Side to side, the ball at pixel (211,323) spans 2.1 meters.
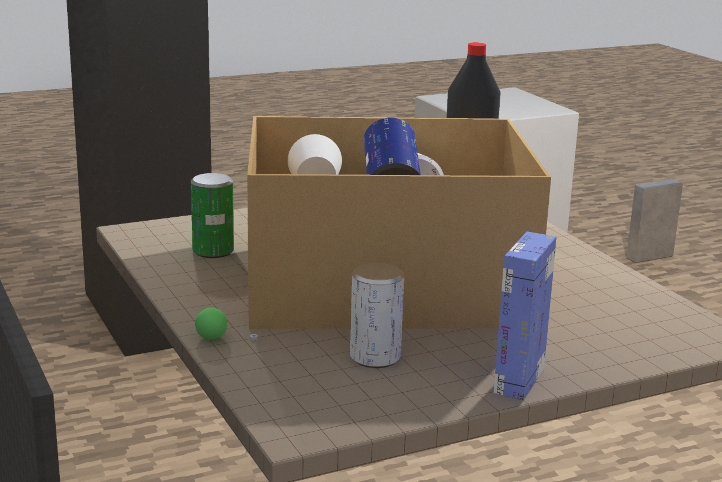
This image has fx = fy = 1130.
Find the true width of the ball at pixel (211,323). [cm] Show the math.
2.1 meters can't be right, so I'll go by the picture.
Depth ≈ 149.7 cm
Edges: (195, 323), (227, 323)
Size in pixels = 227 - 195 = 32 px
Actual size = depth · size in pixels / focal length = 149.7 · 32 / 1130 = 4.2 cm
